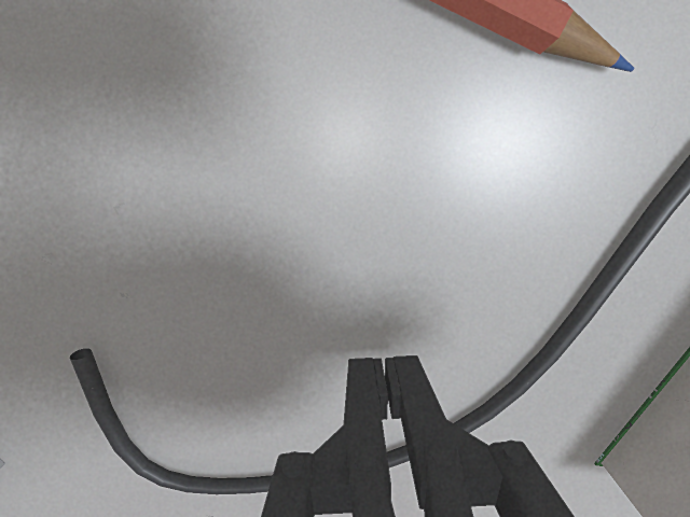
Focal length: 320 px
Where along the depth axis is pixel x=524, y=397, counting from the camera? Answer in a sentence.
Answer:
The depth of pixel x=524, y=397 is 12.5cm.
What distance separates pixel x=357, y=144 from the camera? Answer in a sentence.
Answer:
Pixel x=357, y=144 is at a depth of 8.5cm.
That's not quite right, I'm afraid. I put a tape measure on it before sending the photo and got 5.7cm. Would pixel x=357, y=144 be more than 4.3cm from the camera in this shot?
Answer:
Yes
